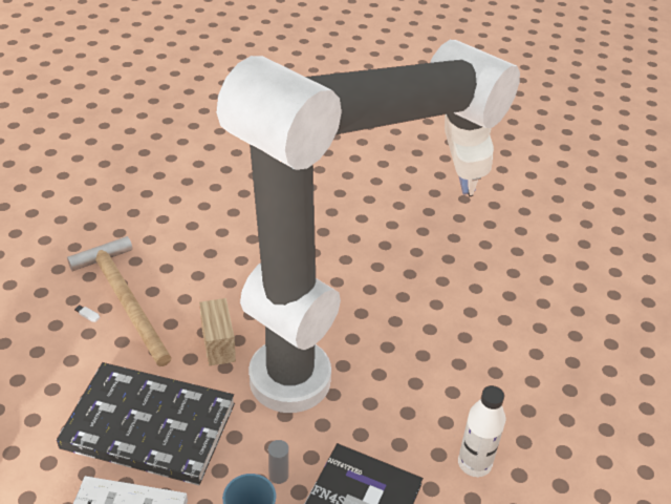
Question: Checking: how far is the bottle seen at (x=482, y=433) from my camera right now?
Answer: ~1170 mm

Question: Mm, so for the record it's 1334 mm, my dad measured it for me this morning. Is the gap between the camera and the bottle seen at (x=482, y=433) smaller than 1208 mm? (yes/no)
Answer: No

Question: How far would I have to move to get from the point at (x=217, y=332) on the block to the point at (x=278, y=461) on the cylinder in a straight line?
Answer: ~285 mm

